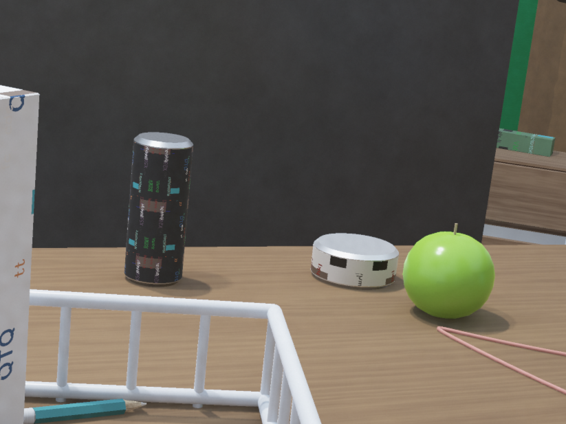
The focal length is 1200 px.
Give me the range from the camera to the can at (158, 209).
106.9 cm

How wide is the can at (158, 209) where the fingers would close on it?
5.3 cm

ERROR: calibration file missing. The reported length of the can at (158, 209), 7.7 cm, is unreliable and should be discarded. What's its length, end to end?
13.8 cm

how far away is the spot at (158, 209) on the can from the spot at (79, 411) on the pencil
30.8 cm

